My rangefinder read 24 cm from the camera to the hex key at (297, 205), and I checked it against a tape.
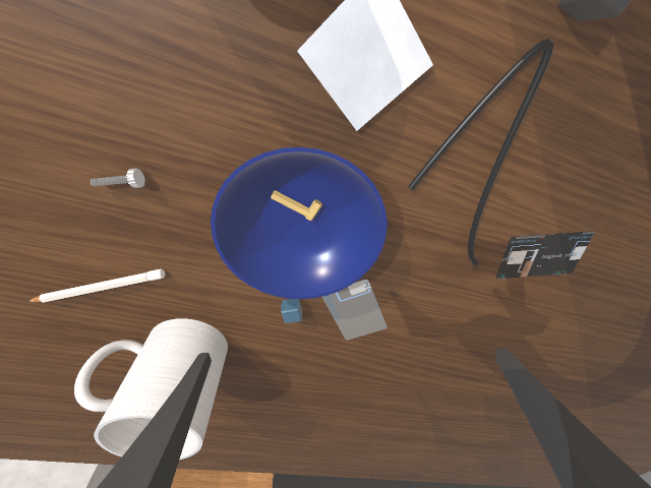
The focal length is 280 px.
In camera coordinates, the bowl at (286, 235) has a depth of 26.3 cm.
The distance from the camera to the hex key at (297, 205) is 24 cm.
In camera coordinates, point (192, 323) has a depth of 31.7 cm.
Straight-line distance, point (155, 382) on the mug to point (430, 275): 28.8 cm.
